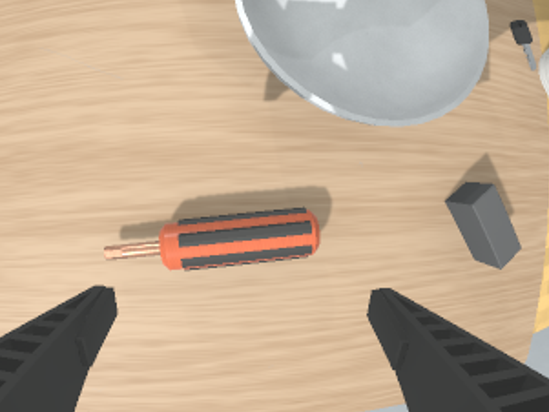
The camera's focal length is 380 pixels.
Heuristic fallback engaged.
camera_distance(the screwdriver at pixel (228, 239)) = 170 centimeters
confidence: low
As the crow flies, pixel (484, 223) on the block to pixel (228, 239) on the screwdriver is 14.4 centimeters.
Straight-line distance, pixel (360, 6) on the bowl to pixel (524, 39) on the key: 13.6 centimeters.
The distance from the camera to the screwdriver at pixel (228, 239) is 18.1 centimeters.
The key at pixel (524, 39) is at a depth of 22.5 centimeters.
